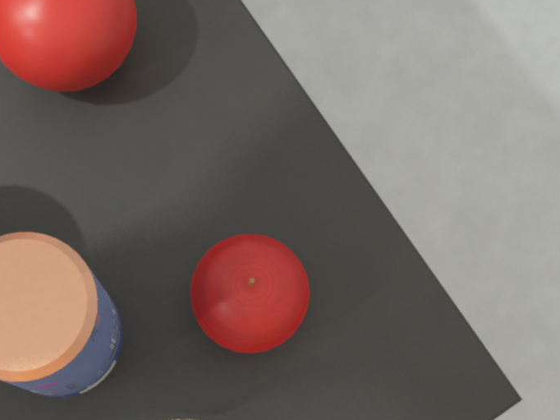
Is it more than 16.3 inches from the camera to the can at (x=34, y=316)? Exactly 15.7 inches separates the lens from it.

no

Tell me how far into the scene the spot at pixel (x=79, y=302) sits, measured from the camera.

15.8 inches

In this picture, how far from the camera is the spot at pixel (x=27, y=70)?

19.5 inches

